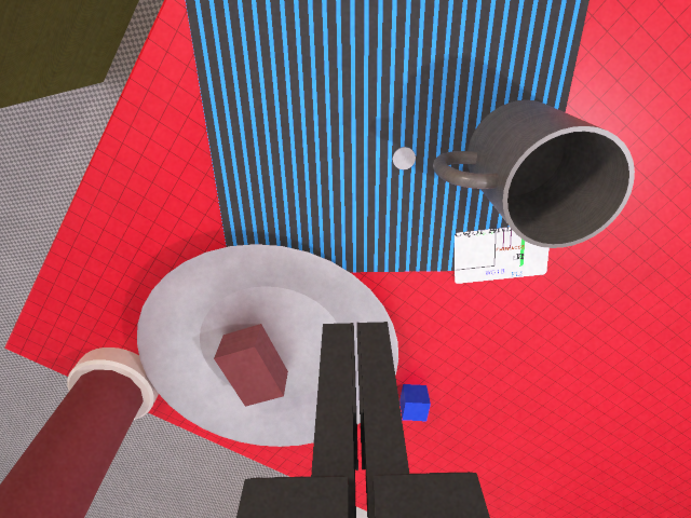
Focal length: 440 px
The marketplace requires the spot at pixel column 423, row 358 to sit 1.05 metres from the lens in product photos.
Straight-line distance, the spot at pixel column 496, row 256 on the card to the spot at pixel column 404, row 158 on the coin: 0.13 metres.
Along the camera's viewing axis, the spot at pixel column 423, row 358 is 0.47 metres out.
